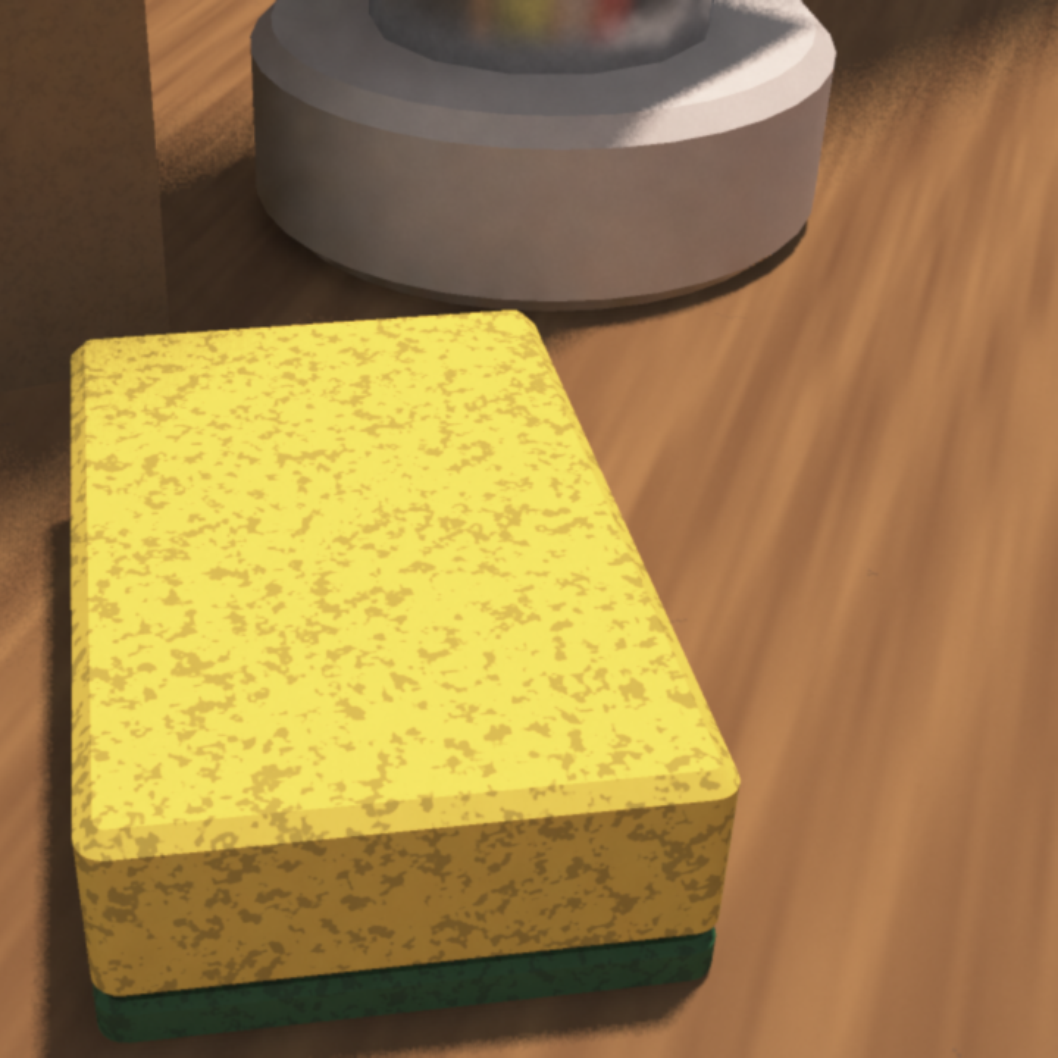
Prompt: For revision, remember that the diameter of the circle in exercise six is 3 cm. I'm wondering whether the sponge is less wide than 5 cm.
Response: No

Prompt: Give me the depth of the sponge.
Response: 18 cm

